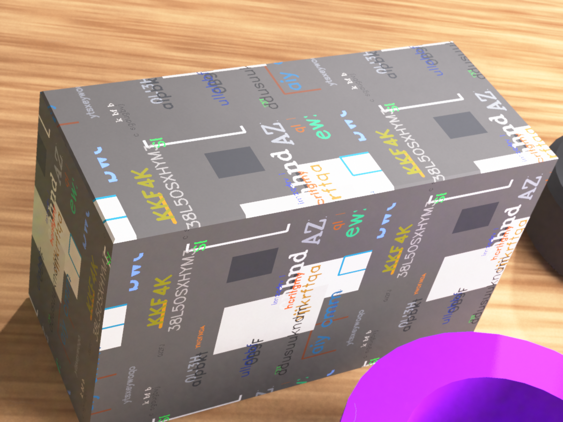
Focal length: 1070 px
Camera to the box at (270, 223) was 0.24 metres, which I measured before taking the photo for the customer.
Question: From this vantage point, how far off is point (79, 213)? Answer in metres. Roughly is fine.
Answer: 0.24 metres

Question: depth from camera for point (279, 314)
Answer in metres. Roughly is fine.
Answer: 0.27 metres

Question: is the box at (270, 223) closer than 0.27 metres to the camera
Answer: Yes

